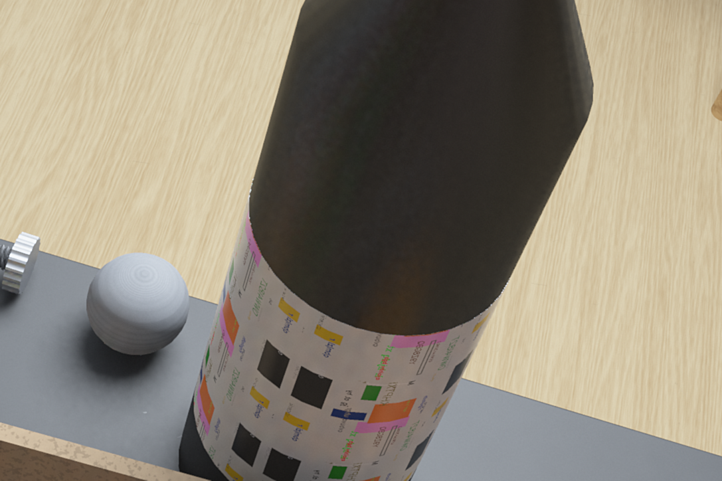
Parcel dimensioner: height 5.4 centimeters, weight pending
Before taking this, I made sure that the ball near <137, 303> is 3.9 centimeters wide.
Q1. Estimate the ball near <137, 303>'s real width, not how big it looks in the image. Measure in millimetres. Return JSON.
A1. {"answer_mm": 39}

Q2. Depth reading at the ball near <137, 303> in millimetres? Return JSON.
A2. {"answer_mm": 644}

